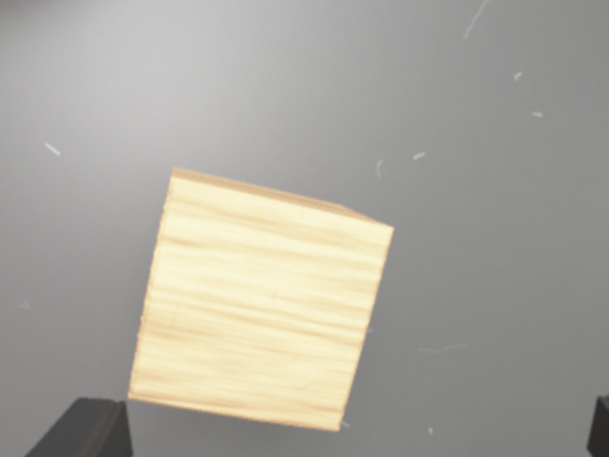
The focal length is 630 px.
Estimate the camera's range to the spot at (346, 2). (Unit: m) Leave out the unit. 0.142
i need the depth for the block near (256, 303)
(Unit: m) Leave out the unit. 0.107
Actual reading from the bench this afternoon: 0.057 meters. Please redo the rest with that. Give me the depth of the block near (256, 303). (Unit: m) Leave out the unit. 0.057
